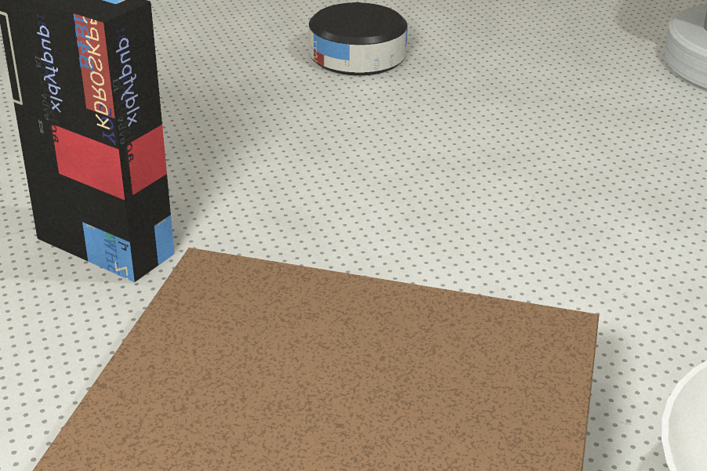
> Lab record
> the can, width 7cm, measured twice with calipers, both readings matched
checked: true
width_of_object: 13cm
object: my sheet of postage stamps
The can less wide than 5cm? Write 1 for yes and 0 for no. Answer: 0
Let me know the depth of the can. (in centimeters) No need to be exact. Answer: 75
